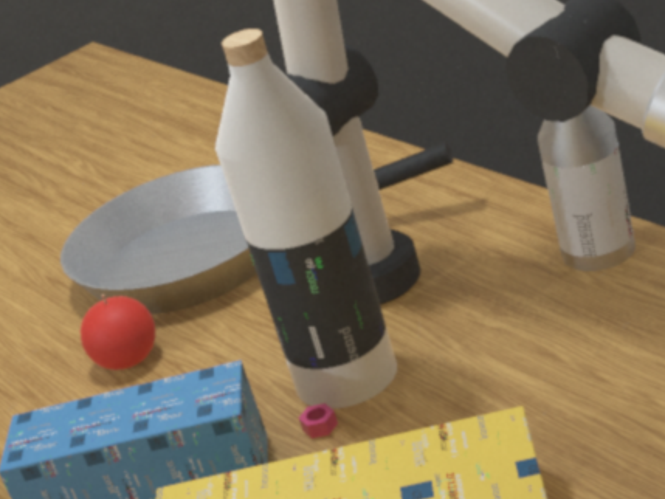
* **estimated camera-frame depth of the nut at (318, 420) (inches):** 45.2
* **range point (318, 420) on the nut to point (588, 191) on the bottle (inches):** 11.8
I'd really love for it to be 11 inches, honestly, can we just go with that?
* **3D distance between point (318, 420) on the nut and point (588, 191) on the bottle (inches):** 11.8
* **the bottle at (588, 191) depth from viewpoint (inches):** 48.1
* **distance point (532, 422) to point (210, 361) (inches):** 12.8
